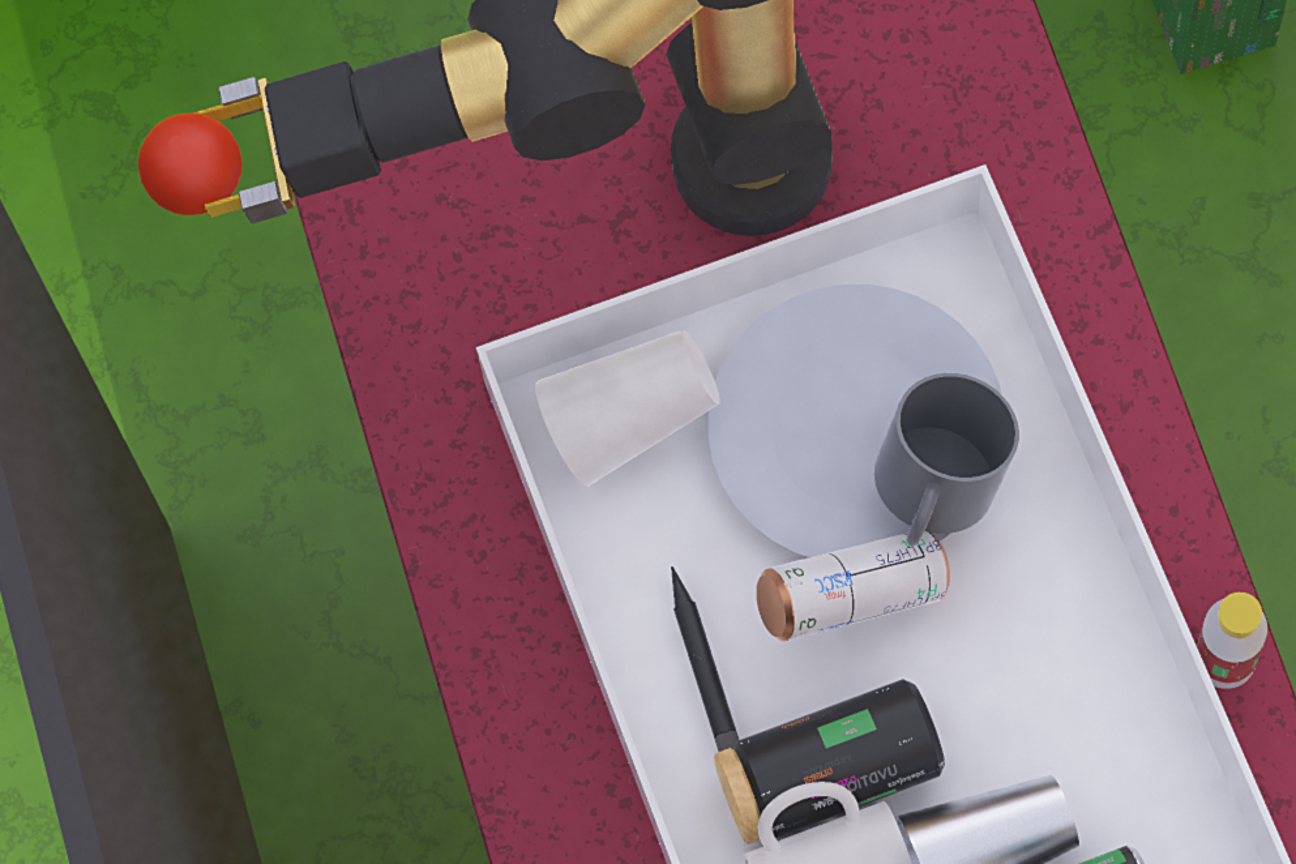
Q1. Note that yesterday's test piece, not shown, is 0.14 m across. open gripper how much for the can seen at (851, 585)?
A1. ~0.05 m

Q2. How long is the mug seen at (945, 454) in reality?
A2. ~0.13 m

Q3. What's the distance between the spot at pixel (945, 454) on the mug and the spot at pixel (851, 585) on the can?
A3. ~0.15 m

